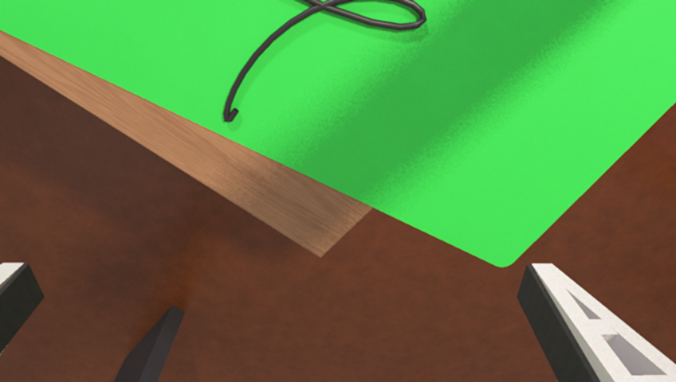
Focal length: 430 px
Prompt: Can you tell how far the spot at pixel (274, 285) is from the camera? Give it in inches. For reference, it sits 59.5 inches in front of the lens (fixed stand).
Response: That's 59.5 inches.

